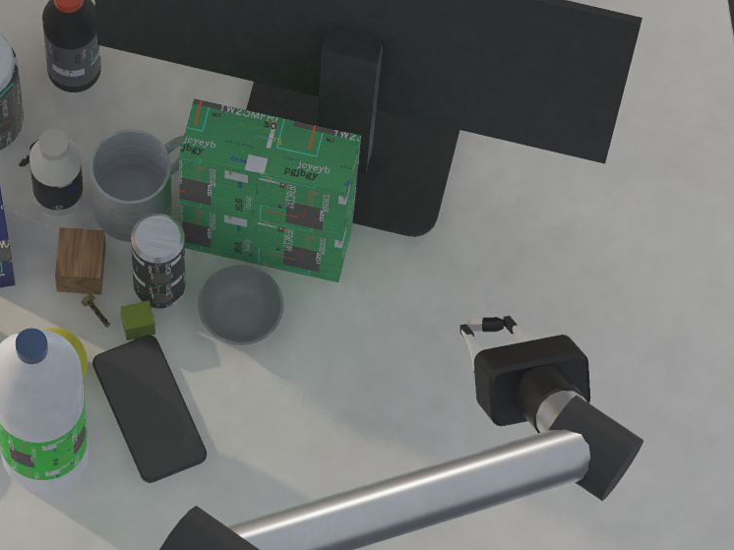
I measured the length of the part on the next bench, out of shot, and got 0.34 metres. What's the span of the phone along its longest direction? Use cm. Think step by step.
Depth ≈ 371.6 cm
Edge pixels: (122, 345), (177, 473)
Span in the image = √((177 - 122)² + (473 - 345)²) = 139 px
Focal length ≈ 3700 px
Real span = depth × span in the image / focal length = 371.6 × 139 / 3700 = 14.0 cm
